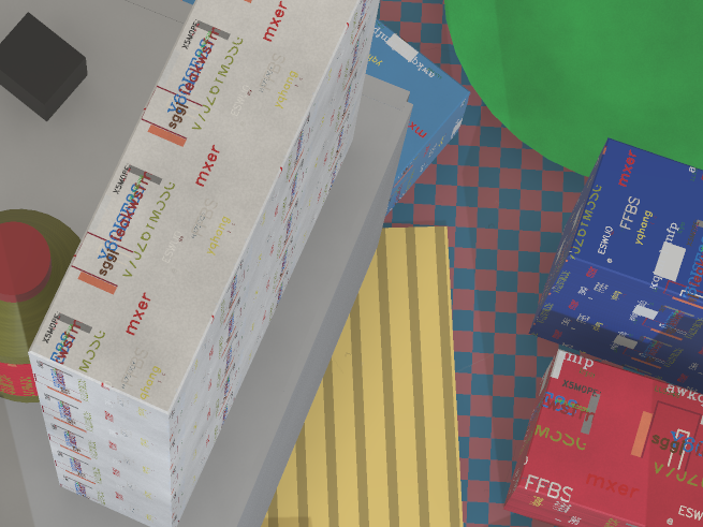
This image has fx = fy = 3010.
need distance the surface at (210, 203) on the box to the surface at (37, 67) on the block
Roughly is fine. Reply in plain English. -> I'd say 29 cm.
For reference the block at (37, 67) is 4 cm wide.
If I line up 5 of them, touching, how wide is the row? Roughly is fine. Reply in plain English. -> Going by the figure you gave, it's 20 cm.
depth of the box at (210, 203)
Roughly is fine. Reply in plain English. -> The depth is 112 cm.
